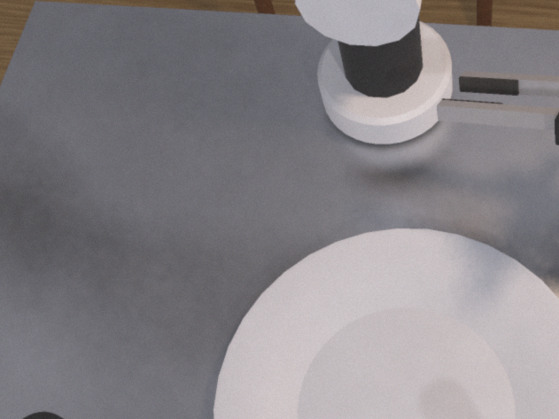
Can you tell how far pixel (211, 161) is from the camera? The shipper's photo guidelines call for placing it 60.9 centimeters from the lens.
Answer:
Looks like 69.8 centimeters.
